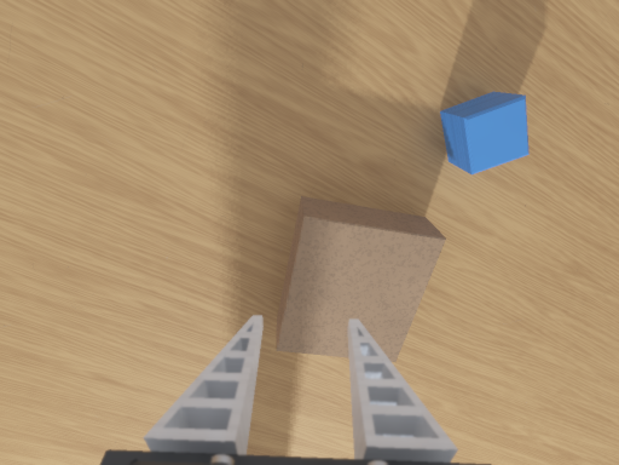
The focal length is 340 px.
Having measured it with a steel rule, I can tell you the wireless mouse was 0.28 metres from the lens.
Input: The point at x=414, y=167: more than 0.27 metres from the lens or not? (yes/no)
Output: no
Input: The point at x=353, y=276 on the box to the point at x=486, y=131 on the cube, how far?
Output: 0.11 metres
